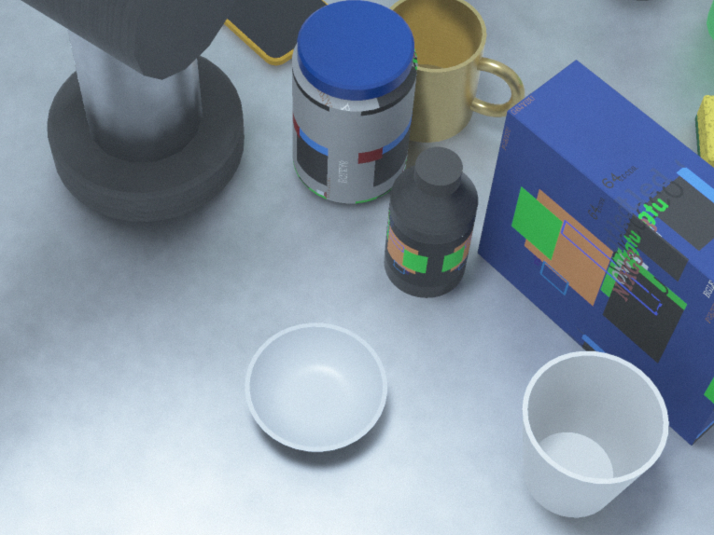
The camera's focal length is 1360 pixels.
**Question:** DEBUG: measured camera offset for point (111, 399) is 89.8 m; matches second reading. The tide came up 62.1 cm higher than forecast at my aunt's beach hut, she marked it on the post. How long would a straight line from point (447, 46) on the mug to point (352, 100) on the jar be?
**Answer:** Approx. 17.2 cm

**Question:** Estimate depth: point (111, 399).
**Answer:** 89.8 m can't be right. It looks like about 89.8 cm.

